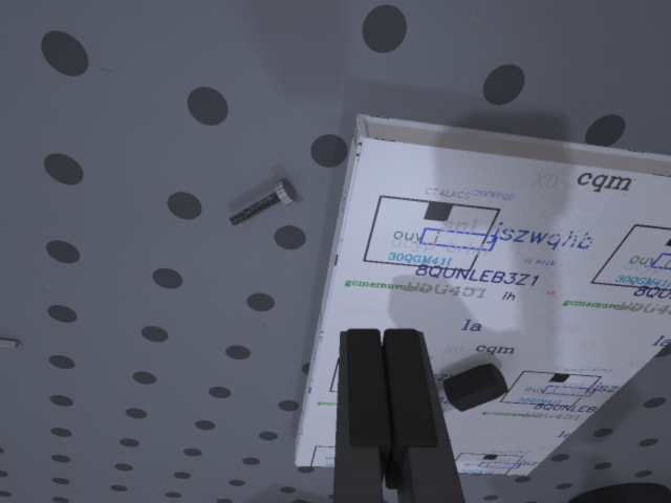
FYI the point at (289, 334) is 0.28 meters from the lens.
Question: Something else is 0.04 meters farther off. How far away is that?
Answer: 0.32 meters.

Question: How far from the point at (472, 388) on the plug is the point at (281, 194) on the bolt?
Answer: 0.163 meters.

